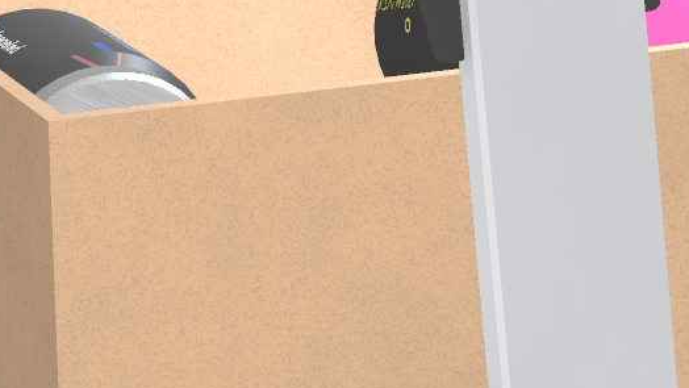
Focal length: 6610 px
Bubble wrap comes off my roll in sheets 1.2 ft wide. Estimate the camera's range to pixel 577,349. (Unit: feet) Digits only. 5.8
